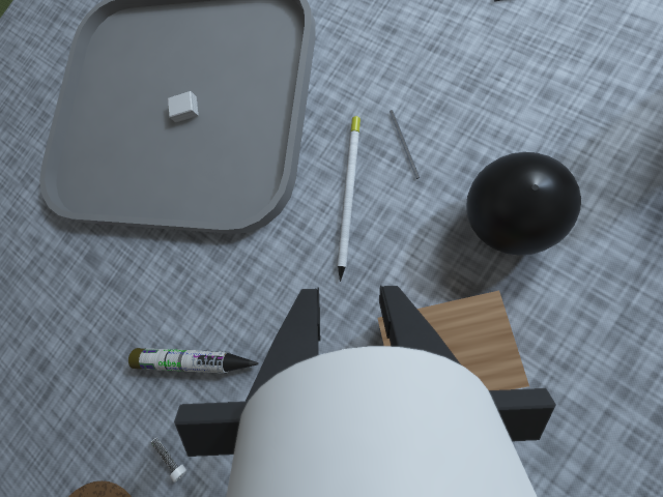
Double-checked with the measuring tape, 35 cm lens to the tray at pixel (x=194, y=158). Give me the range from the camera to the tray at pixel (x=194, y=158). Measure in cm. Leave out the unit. 35
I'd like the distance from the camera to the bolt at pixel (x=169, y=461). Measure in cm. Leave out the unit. 29.9
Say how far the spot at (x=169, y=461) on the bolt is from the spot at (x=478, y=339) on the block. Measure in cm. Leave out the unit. 25.4
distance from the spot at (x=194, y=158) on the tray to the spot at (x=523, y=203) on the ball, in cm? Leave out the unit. 27.7
